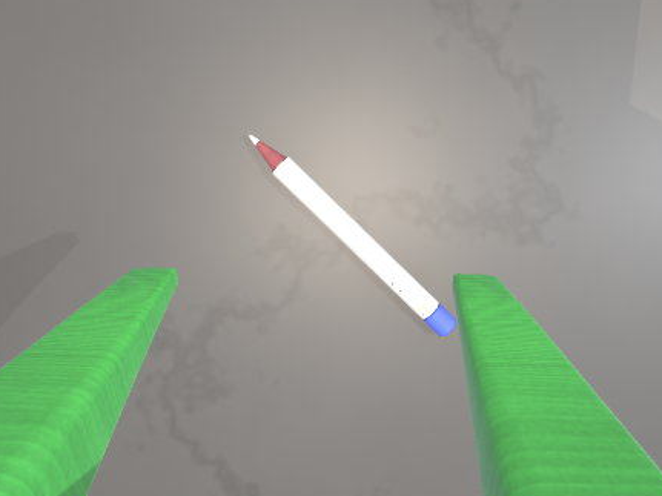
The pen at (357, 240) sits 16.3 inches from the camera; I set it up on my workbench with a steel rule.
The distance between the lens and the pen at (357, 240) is 16.3 inches.
